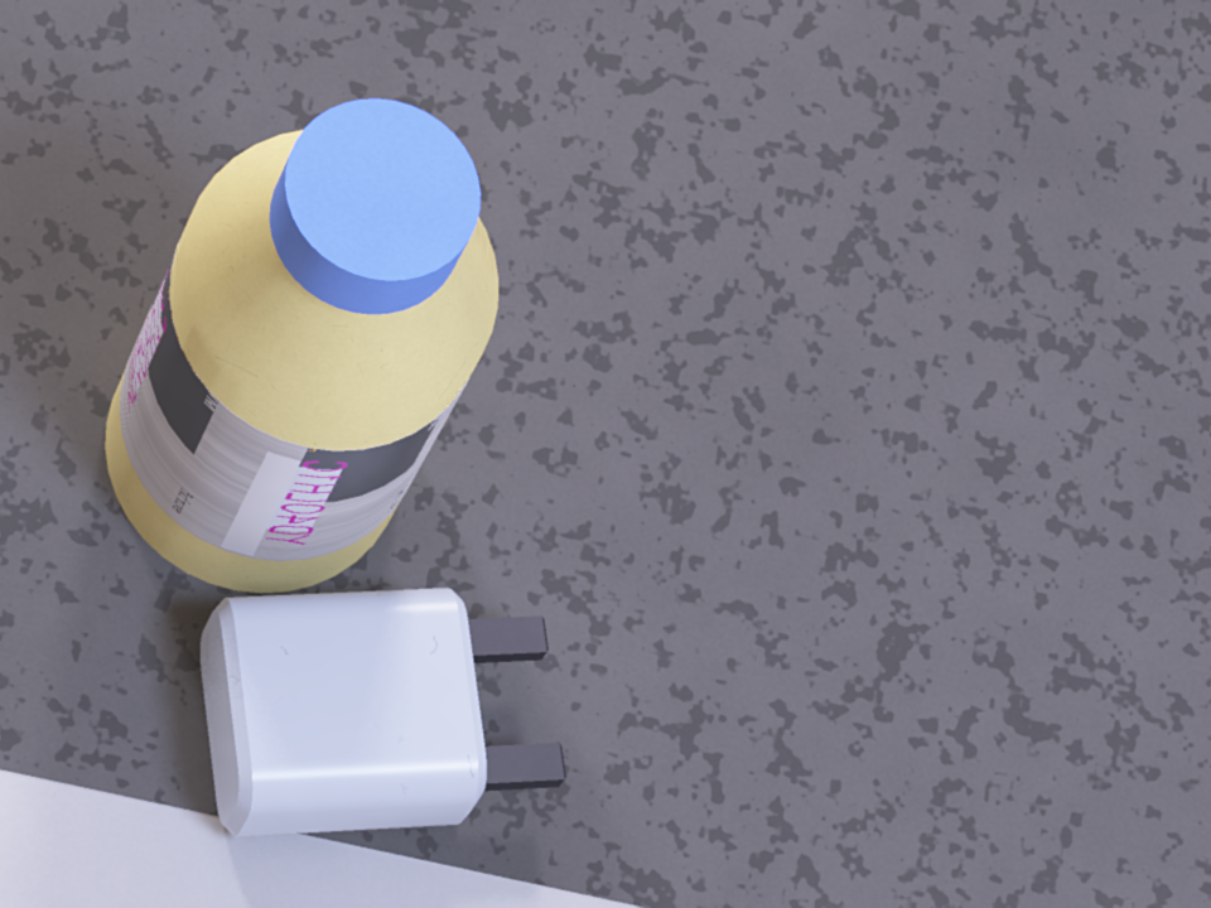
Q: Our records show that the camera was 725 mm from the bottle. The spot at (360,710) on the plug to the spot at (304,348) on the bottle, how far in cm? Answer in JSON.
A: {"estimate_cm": 5.7}
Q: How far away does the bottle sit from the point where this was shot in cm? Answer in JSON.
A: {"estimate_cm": 72.5}
